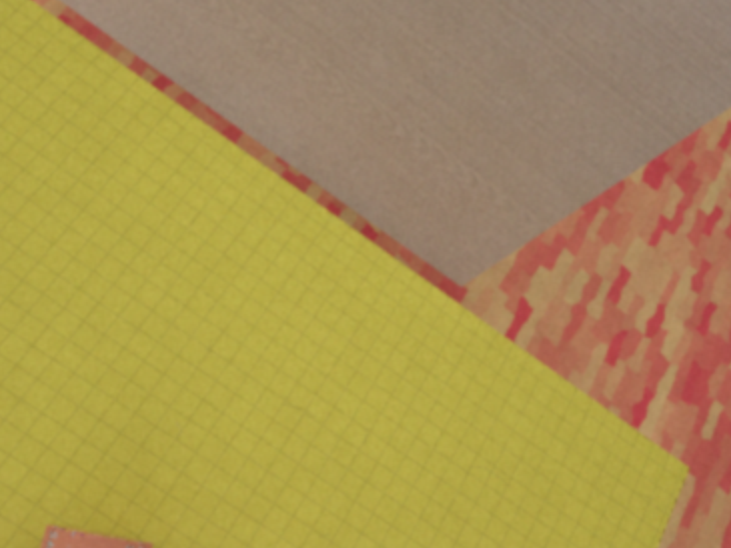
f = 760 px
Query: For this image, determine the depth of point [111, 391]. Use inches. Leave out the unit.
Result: 10.4
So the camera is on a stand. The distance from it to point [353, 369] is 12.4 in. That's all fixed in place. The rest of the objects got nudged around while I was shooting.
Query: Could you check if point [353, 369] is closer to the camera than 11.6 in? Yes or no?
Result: No.
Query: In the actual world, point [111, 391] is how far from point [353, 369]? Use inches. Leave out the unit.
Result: 3.8
